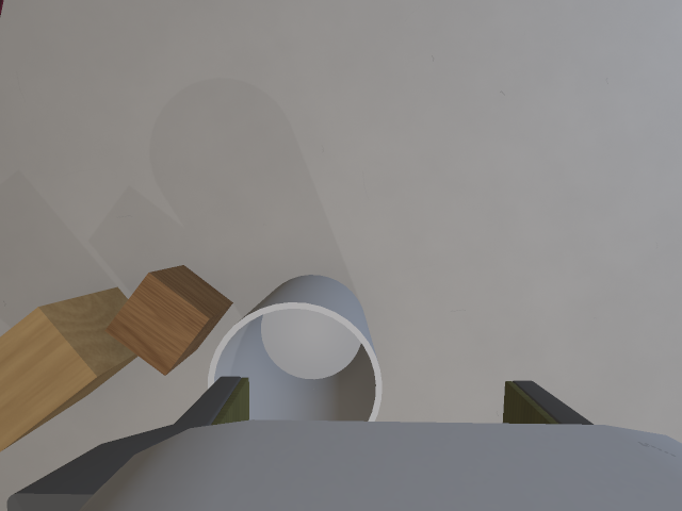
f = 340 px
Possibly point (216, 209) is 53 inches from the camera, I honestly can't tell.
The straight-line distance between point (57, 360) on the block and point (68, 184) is 5.3 inches.
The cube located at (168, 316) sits 8.4 inches from the camera.
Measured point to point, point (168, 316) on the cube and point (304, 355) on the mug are 3.9 inches apart.
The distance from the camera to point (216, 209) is 10.1 inches.
